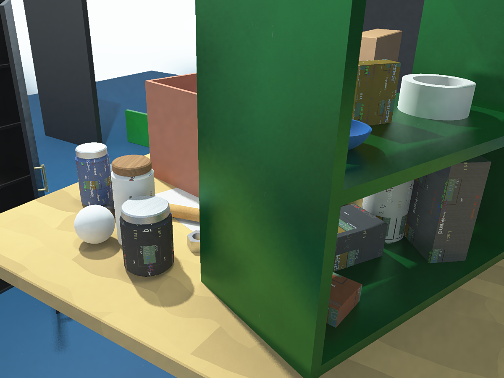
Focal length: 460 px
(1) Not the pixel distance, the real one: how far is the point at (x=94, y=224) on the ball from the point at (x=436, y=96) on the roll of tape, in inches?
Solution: about 22.4 inches
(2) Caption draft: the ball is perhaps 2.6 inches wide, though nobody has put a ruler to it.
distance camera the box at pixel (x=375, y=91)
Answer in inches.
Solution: about 24.6 inches
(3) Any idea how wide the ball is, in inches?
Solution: about 2.5 inches
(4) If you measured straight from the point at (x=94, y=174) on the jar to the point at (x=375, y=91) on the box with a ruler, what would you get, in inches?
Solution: about 21.6 inches
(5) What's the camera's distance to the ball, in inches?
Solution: about 29.9 inches
